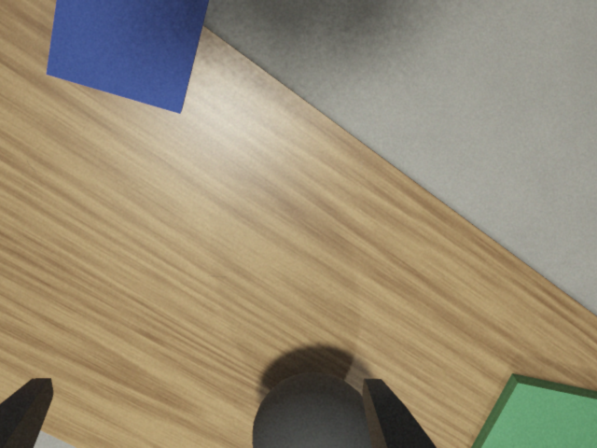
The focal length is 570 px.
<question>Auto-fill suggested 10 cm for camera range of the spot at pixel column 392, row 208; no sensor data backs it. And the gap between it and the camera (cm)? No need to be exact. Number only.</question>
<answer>29</answer>
